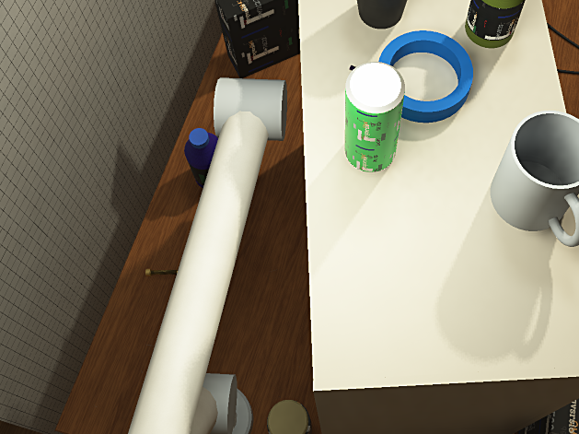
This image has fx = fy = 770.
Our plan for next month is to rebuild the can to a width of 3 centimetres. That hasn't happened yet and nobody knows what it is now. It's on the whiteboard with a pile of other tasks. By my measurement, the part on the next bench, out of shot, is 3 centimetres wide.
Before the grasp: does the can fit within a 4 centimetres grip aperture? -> no
